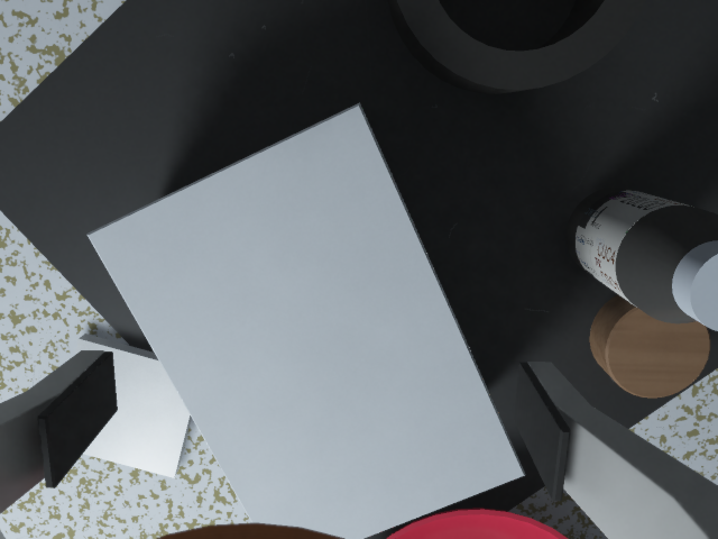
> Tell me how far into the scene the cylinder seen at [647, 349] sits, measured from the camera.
30.6 cm
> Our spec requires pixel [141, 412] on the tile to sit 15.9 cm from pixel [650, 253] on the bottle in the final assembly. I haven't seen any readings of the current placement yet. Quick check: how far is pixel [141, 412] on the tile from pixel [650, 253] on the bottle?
26.3 cm
